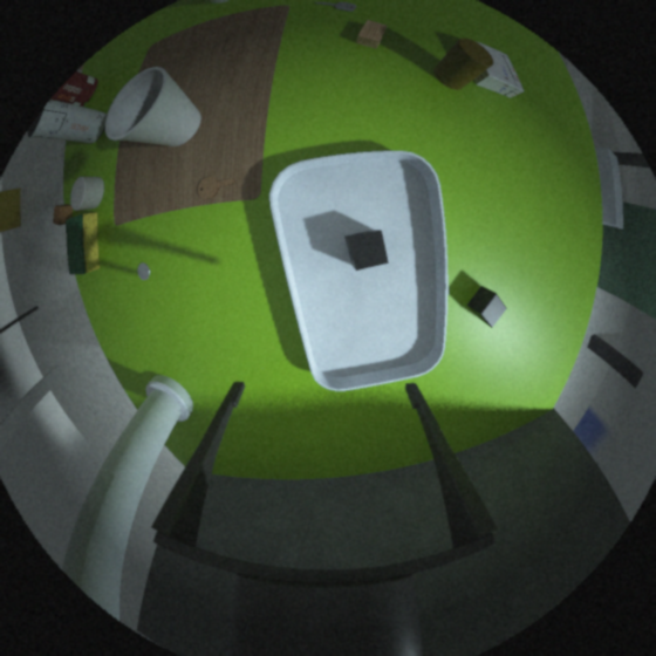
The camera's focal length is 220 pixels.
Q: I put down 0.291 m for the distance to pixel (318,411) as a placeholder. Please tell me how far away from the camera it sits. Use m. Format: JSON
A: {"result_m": 0.317}
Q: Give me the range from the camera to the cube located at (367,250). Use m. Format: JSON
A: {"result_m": 0.188}
